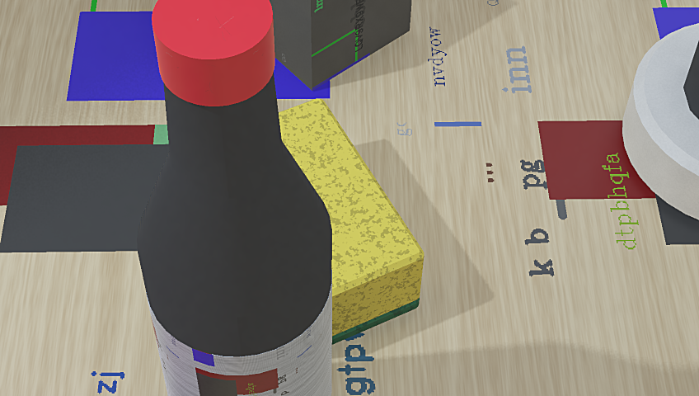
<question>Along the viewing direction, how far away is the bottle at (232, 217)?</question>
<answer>It's roughly 34.7cm from the lens.</answer>
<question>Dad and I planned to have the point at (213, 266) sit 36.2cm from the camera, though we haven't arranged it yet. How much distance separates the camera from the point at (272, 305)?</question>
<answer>Estimated at 36.7cm.</answer>
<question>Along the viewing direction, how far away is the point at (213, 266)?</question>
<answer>About 35.6cm.</answer>
